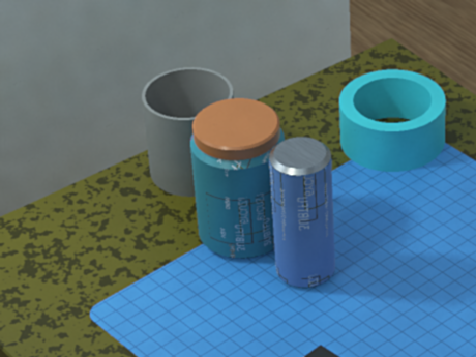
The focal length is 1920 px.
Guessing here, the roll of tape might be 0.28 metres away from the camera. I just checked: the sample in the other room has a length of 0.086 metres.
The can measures 0.05 metres across.
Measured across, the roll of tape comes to 0.1 metres.
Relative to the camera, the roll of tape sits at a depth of 1.82 metres.
